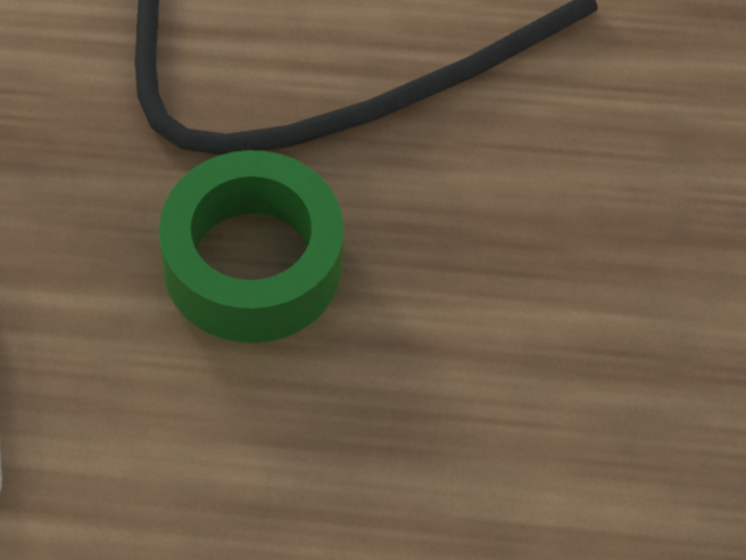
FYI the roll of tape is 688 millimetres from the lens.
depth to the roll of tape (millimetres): 688
